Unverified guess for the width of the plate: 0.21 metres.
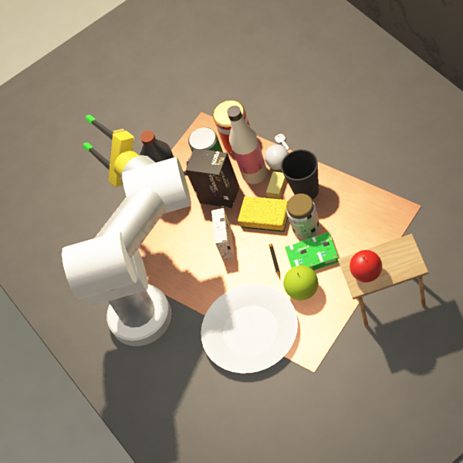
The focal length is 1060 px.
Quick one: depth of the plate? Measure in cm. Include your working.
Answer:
Actual size ≈ 20.1 cm
Edges: (201, 328), (296, 328)
Size in pixels = 296 - 201 = 95 px
Depth = focal length × actual size / size in pixels = 1060 × 20.1 / 95 = 224.3 cm
